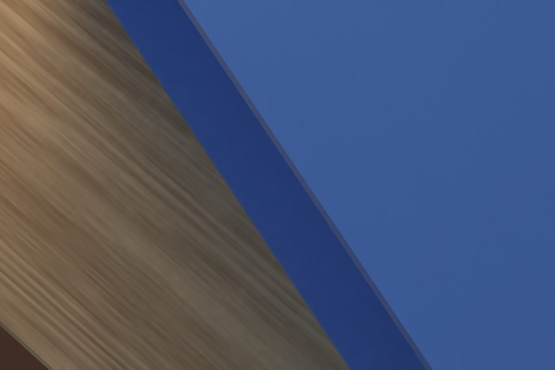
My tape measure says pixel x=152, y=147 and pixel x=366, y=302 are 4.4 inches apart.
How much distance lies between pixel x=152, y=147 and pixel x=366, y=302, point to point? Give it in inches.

4.4 inches.

